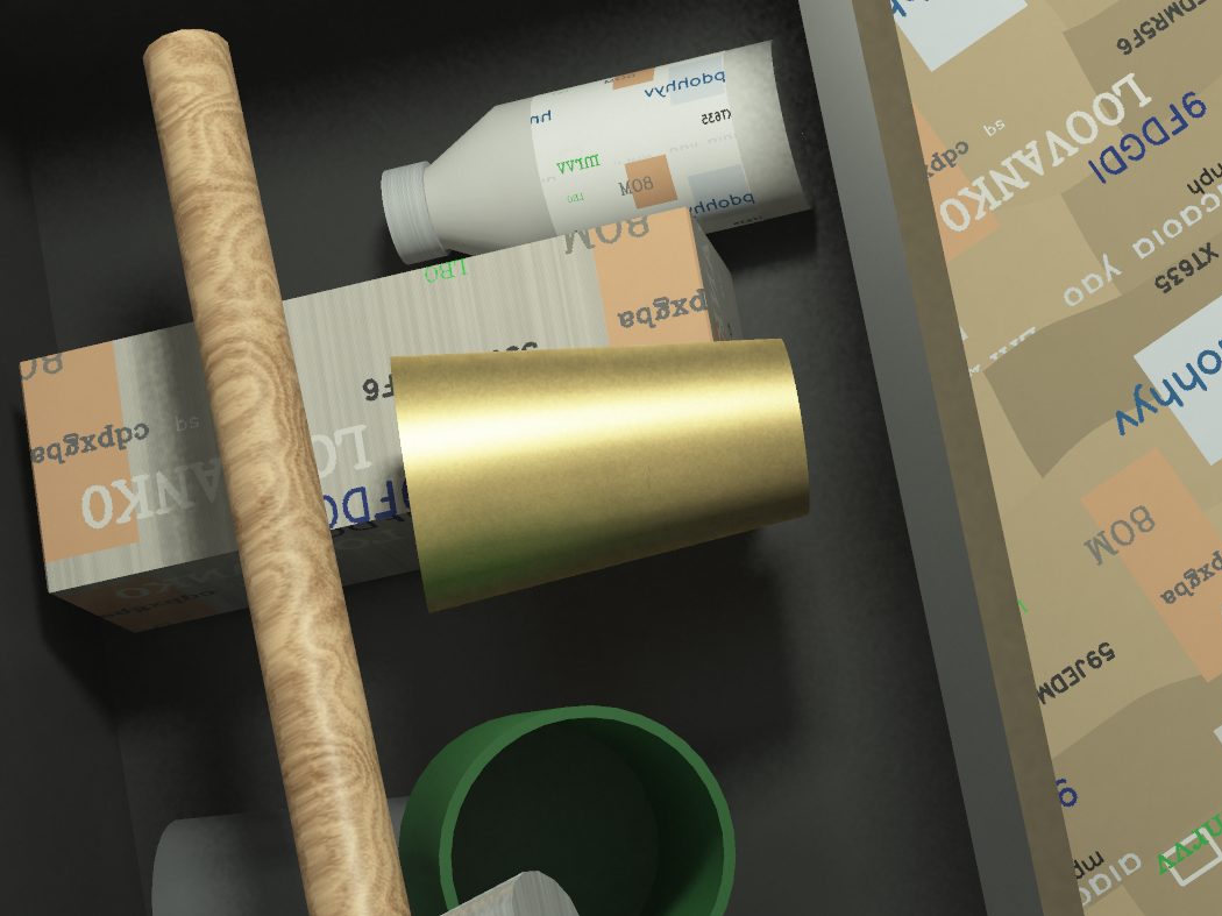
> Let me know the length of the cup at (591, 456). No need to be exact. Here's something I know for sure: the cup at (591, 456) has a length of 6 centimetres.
6 centimetres
